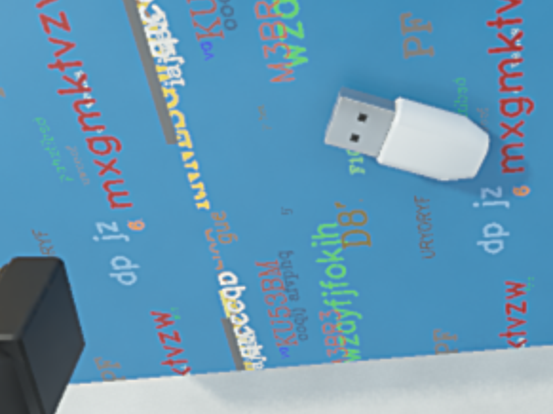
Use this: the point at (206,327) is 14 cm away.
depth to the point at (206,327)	14 cm
